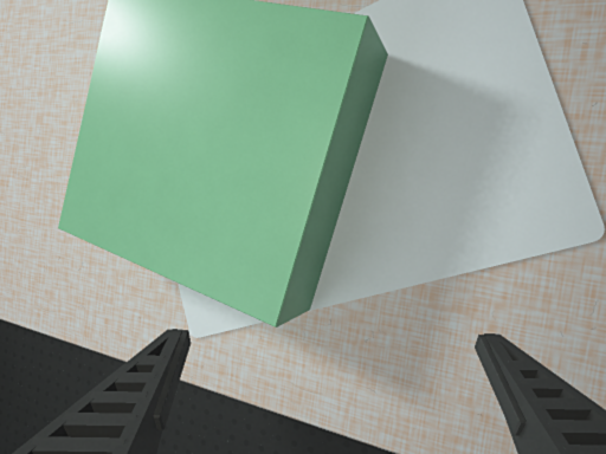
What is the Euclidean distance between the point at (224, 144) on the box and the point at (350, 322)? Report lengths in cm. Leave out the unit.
16.2
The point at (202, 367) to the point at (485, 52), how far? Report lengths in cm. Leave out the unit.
33.5
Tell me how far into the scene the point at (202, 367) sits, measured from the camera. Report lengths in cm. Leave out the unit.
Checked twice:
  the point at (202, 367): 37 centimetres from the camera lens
37
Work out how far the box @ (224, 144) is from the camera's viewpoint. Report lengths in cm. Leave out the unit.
28.5
